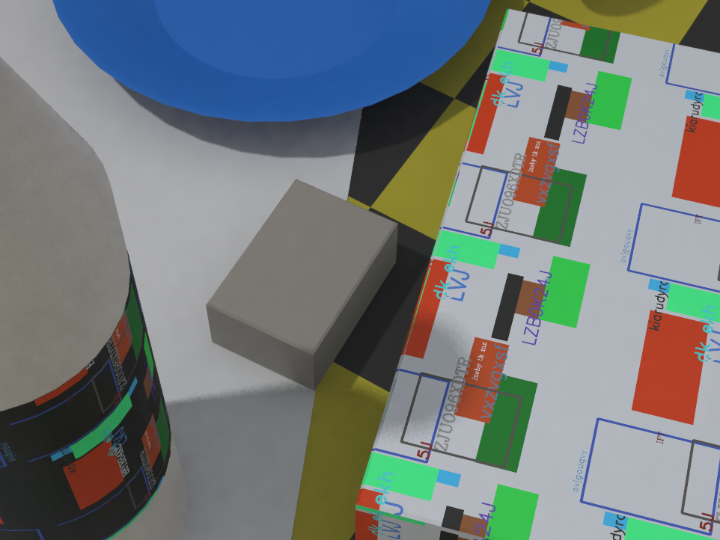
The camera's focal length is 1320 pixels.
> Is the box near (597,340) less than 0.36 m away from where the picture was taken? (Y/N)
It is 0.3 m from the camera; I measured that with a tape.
Y.
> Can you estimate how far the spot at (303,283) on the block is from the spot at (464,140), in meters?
About 0.084 m.
